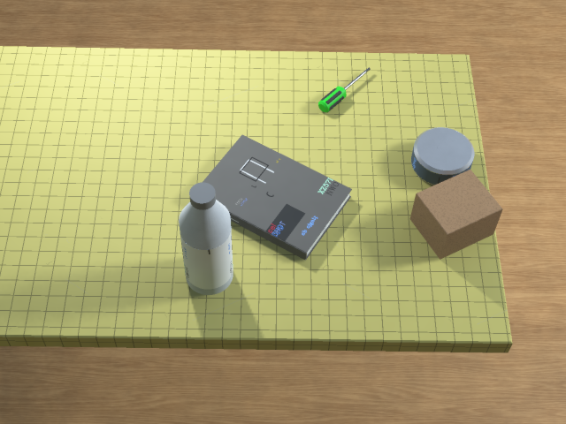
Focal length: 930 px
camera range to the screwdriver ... 1.38 m
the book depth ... 1.27 m
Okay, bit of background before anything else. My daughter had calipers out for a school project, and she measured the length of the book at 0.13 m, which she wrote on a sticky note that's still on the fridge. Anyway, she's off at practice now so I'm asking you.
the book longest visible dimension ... 0.13 m
